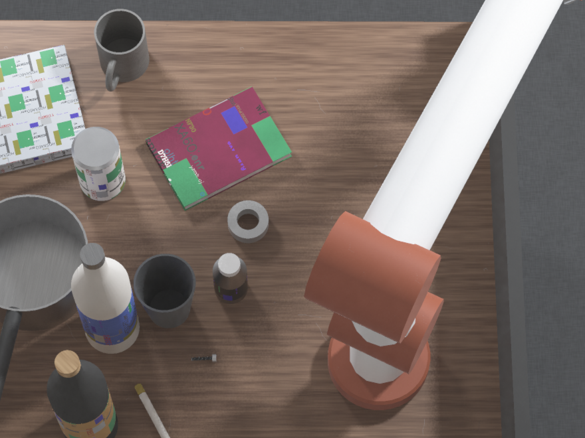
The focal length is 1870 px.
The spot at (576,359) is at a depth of 3.49 m.
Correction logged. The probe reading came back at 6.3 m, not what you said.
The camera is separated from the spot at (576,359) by 6.3 m.
